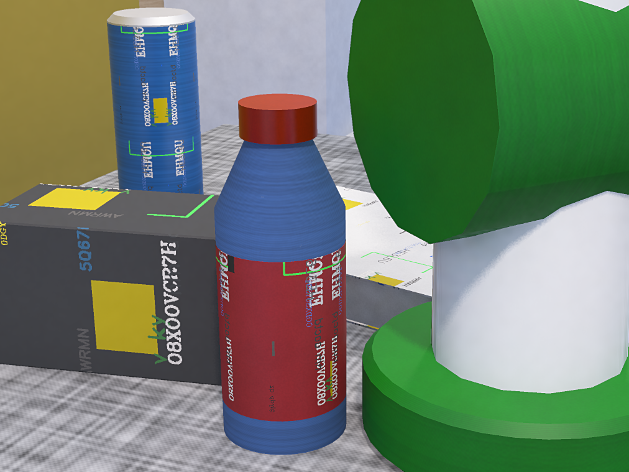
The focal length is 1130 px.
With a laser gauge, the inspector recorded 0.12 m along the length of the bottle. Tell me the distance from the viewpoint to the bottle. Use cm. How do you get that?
True size ~ 12.0 cm (from the question)
Opposite edges: (277, 94), (284, 454)
Size in the image = sqrt((284 - 277)**2 + (454 - 94)**2) = 360 px
Depth = focal length * true size / size in the image = 1130 * 12.0 / 360 = 37.7 cm
